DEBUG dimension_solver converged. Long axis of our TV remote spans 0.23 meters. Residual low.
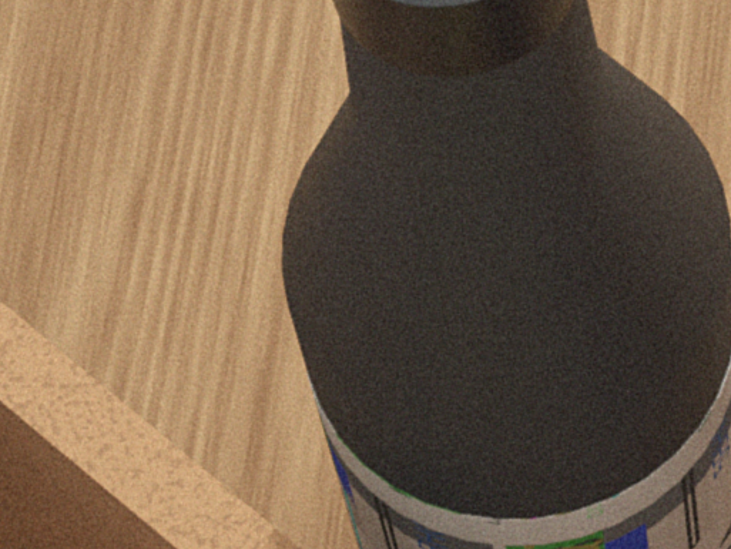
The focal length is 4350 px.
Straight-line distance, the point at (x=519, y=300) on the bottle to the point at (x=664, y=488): 0.06 meters.
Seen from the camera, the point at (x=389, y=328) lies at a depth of 0.55 meters.
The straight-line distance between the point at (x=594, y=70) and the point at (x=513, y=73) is 0.02 meters.
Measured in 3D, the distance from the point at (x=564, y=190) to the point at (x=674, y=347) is 0.04 meters.
